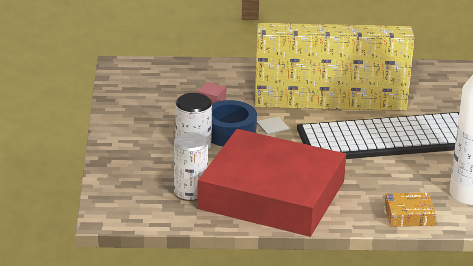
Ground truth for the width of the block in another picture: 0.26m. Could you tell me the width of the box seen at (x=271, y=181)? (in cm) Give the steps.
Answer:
Depth ≈ 281.6 cm
Edge pixels: (208, 165), (334, 196)
Apparent size = sqrt((334 - 208)^2 + (196 - 165)^2) = 130 px
Focal length ≈ 1450 px
True size = depth * apparent size / focal length = 281.6 * 130 / 1450 = 25.2 cm
